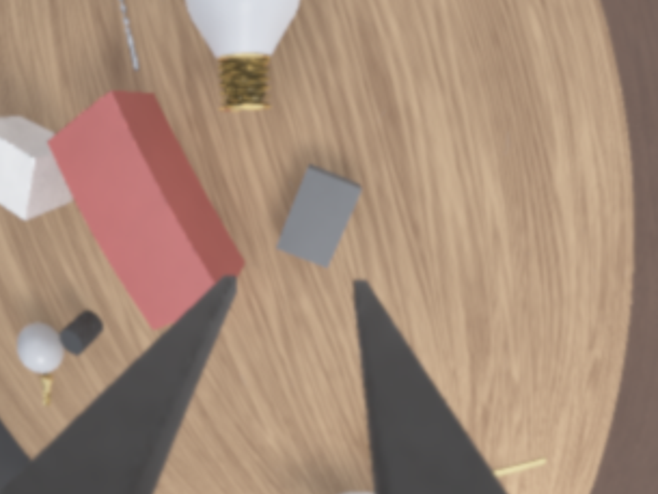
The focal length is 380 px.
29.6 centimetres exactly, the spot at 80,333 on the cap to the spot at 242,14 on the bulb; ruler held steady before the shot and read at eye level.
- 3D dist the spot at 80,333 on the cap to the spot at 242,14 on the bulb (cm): 29.6
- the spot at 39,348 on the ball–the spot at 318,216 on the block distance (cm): 30.1
